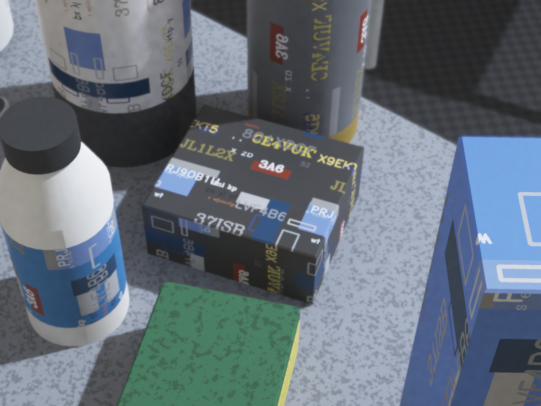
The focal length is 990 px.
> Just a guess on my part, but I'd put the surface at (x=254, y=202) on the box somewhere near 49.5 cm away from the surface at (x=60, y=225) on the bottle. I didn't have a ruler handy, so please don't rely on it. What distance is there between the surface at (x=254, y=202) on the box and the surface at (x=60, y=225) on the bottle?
10.5 cm
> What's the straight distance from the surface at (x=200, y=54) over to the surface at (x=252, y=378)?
24.7 cm
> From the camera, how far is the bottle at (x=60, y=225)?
39.2 cm
